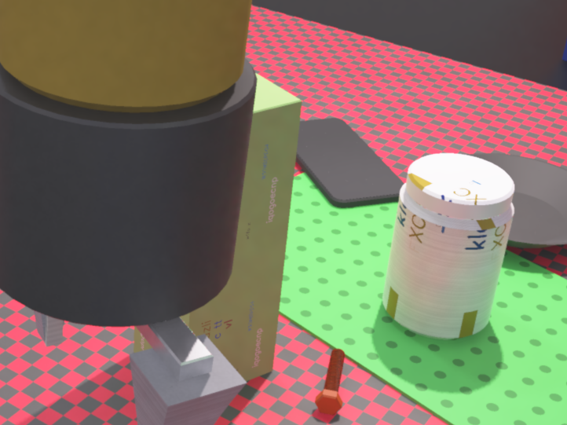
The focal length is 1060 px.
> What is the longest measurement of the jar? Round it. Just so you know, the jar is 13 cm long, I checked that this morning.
13 cm
